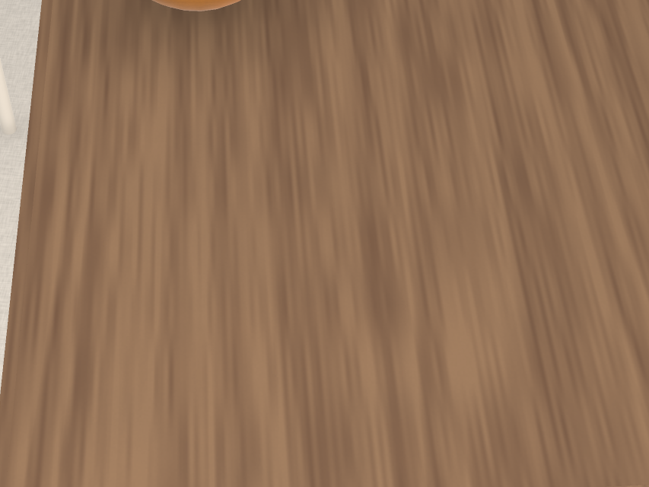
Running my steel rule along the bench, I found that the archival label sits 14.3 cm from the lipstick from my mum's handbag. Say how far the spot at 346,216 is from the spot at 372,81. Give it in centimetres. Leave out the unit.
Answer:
6.2
